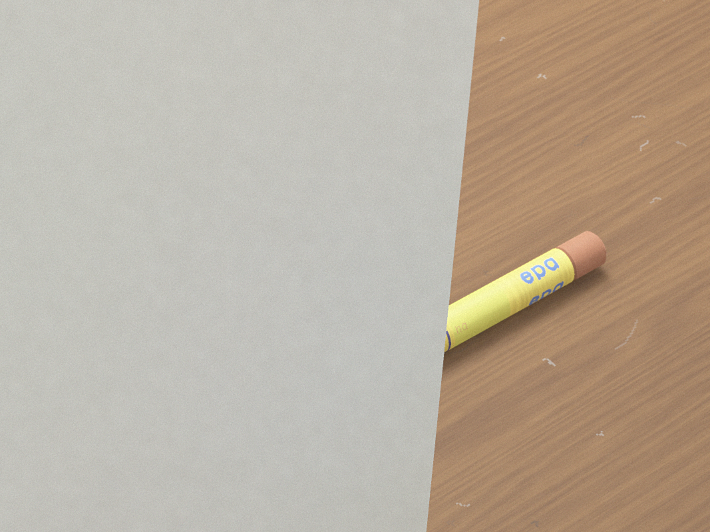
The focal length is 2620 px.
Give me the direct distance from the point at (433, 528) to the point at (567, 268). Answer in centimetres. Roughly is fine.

10

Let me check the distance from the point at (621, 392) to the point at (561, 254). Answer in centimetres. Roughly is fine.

5

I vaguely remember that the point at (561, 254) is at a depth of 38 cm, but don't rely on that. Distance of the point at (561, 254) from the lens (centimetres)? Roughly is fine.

79

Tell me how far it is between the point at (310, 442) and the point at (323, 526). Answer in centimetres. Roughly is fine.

3

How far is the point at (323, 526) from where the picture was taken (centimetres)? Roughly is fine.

54

